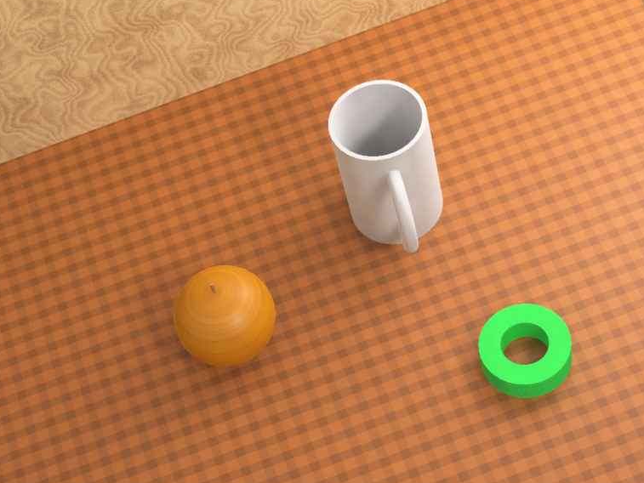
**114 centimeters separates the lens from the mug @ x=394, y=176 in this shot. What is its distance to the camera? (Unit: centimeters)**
114 centimetres

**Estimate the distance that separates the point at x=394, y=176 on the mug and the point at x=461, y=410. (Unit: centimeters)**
Roughly 16 centimetres

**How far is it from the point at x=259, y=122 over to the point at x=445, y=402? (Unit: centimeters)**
Roughly 28 centimetres

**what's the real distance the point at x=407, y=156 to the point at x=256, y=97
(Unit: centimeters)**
Roughly 20.8 centimetres

